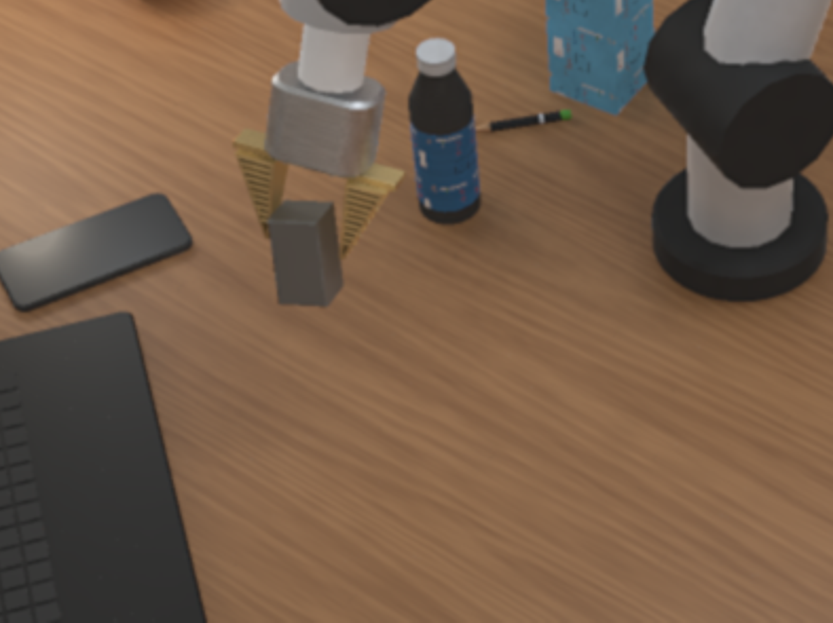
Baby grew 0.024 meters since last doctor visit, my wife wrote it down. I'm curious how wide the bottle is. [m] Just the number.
0.05
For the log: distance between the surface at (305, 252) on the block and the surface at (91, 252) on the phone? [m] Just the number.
0.32
